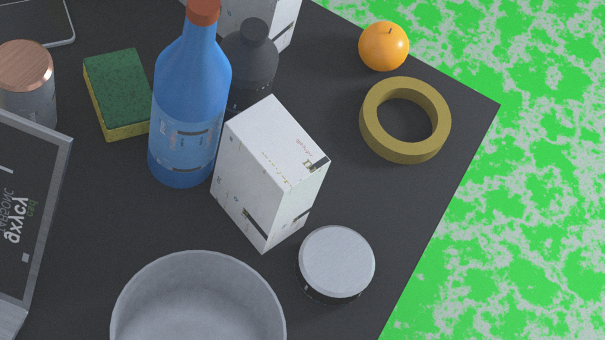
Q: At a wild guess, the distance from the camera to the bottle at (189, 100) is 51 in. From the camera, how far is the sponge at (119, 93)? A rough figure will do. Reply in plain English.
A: The sponge at (119, 93) is at a depth of 46 in.
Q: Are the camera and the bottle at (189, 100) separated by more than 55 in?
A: Nope
